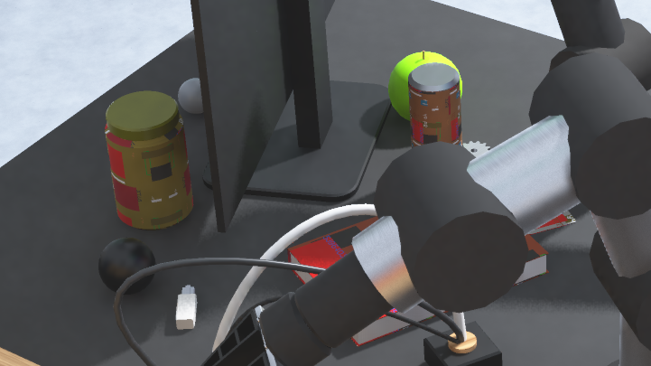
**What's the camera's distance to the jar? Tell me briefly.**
Depth: 2.13 metres.

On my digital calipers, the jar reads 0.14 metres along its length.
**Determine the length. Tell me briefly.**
0.14 metres.

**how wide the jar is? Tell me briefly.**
0.08 metres

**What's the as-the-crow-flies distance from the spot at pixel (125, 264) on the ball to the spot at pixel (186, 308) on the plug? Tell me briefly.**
Straight line: 0.07 metres.

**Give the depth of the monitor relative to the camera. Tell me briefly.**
It's 2.11 metres away.

